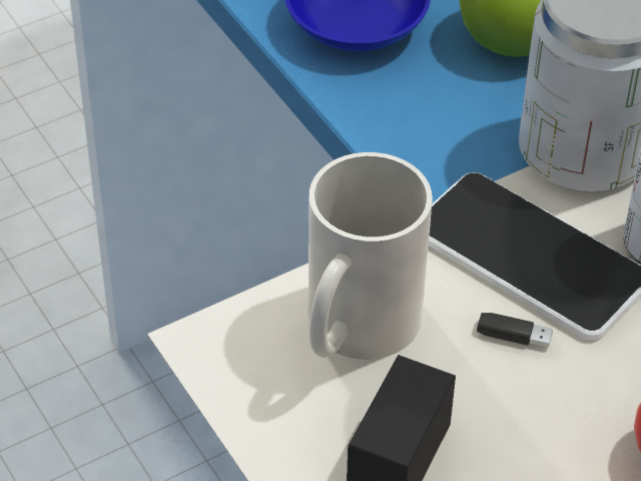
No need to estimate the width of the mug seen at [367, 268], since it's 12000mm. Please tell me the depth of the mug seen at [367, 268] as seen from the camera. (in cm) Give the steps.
12000mm can't be right, so I'll go by the picture.
True span ~ 6.8 cm
Opposite edges: (308, 254), (427, 257)
Span in the image = sqrt((427 - 308)**2 + (257 - 254)**2) = 119 px
Focal length ~ 1770 px
Distance = focal length * true span / span in the image = 1770 * 6.8 / 119 = 101.1 cm
